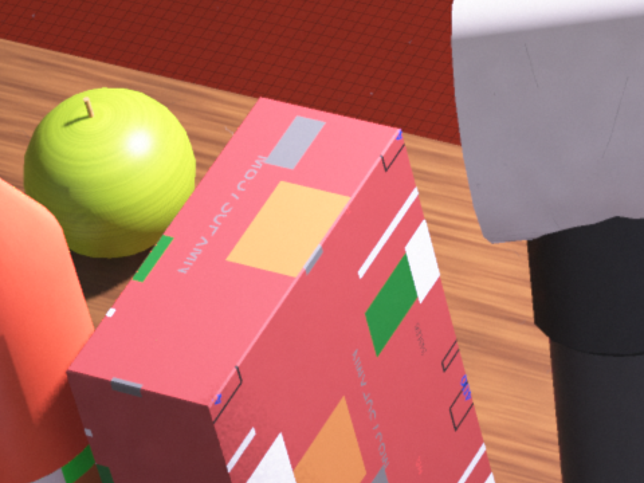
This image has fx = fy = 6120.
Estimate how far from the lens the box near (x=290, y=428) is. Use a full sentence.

The camera sees the box near (x=290, y=428) at a depth of 2.32 meters.

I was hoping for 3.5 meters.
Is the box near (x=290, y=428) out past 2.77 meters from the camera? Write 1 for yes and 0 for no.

0

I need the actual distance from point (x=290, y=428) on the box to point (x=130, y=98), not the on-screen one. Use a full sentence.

Point (x=290, y=428) on the box and point (x=130, y=98) are 0.35 meters apart.

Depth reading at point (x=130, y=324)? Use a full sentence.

The depth of point (x=130, y=324) is 2.3 meters.

